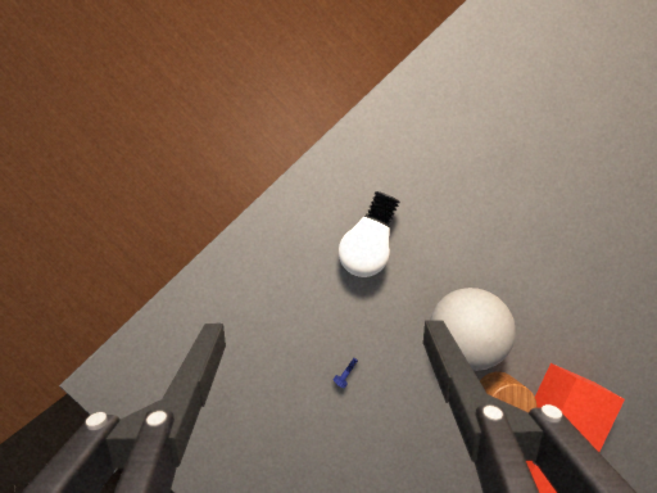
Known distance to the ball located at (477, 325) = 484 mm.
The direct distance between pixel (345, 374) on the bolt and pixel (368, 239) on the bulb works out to 187 mm.
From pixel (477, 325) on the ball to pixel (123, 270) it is 1233 mm.
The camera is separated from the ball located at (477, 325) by 484 mm.
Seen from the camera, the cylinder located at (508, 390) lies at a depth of 546 mm.
